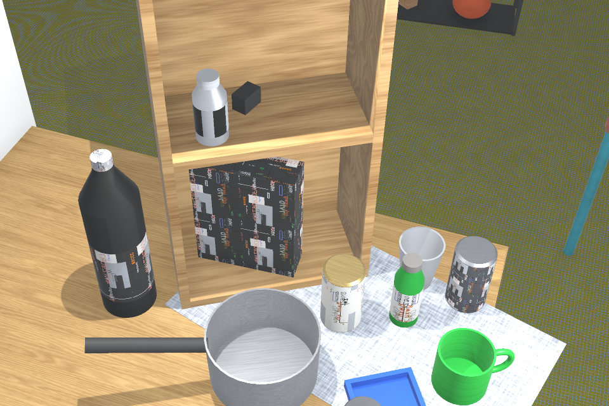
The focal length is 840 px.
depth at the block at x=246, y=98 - 47.3 inches
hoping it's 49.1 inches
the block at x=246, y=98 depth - 47.3 inches
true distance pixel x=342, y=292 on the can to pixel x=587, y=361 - 40.9 inches
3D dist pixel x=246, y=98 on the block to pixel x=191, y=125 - 3.4 inches
